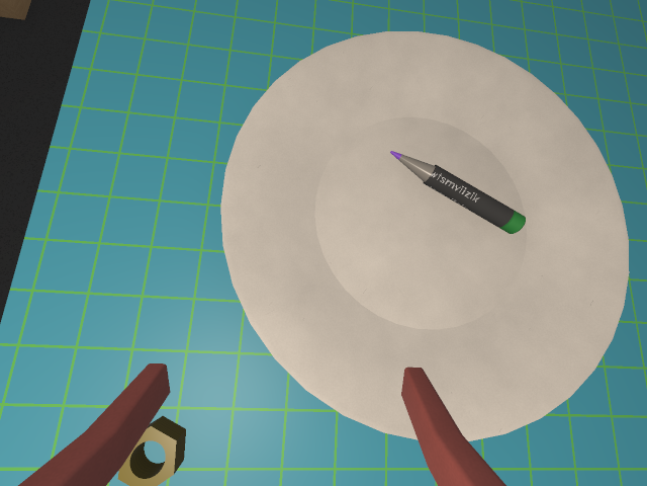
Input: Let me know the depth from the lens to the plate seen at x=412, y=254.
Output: 18.4 centimeters
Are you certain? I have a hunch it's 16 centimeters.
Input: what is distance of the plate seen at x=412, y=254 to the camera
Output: 18.4 centimeters
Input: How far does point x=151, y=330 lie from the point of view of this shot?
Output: 16.3 centimeters
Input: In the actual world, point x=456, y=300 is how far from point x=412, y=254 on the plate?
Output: 4 centimeters
